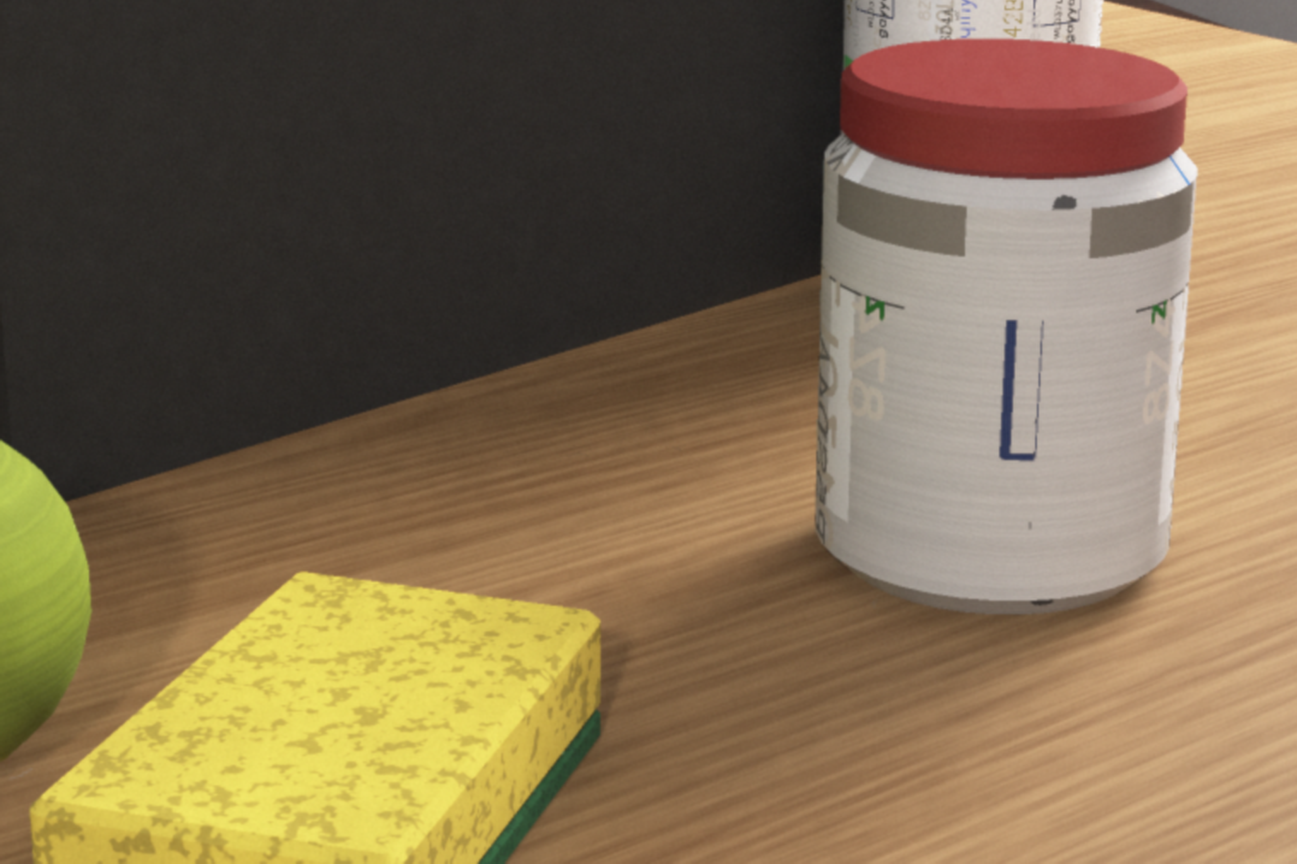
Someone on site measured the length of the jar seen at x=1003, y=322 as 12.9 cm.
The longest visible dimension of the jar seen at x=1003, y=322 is 12.9 cm.
